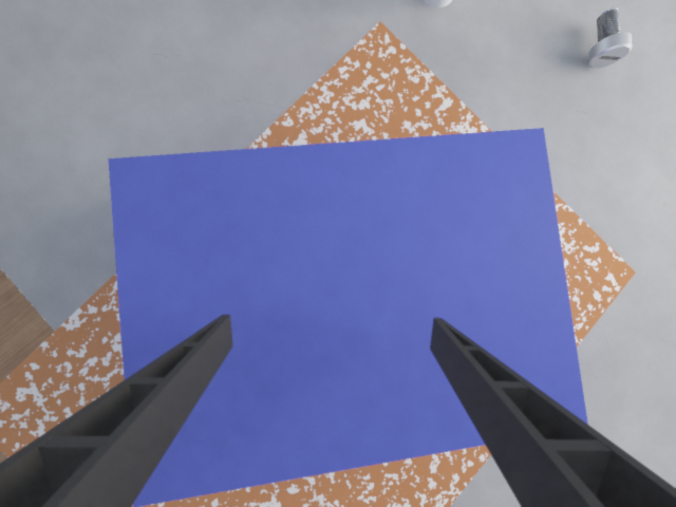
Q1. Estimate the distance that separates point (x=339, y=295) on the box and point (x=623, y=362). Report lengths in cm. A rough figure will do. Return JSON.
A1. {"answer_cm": 24}

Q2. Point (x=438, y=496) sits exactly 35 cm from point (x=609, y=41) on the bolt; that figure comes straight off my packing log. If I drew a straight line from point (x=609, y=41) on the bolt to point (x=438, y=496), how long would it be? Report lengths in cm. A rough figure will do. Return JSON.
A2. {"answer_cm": 35}

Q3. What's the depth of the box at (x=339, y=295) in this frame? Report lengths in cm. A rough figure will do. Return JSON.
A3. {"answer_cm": 13}

